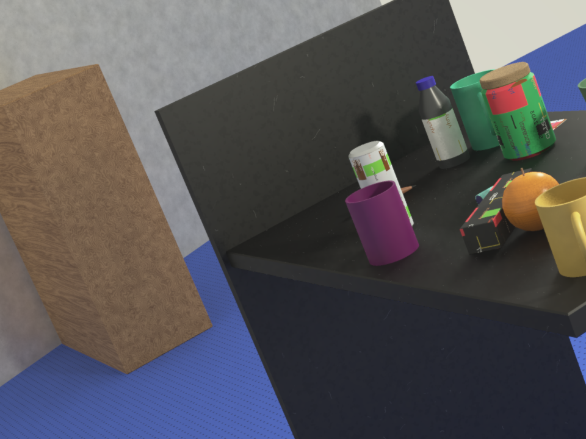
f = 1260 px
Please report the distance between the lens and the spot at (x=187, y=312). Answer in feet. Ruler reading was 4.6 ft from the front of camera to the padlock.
Approximately 15.2 ft.

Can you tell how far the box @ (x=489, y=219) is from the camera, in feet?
That's 5.2 ft.

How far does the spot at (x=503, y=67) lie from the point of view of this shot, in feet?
It's about 6.4 ft away.

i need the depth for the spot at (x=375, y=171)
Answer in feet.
Around 5.8 ft.

